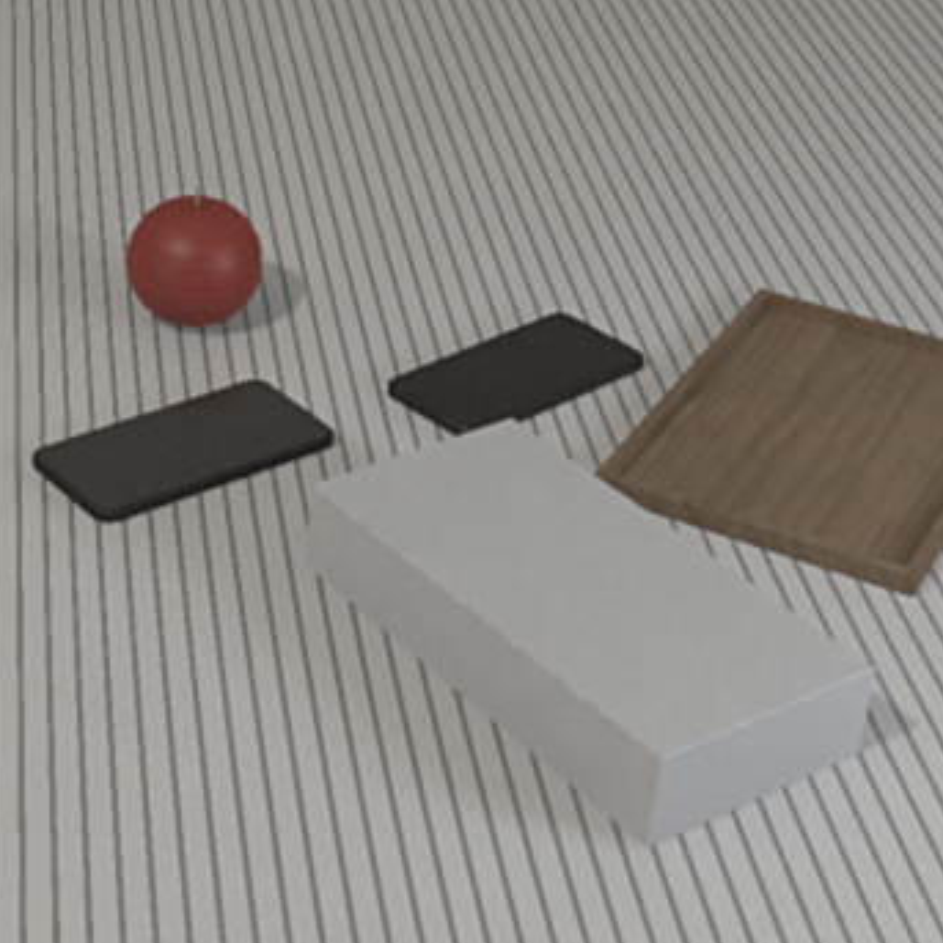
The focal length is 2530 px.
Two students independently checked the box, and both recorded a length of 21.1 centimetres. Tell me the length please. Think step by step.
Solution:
Real span ~ 21.1 cm, as given
Answer: 21.1 cm
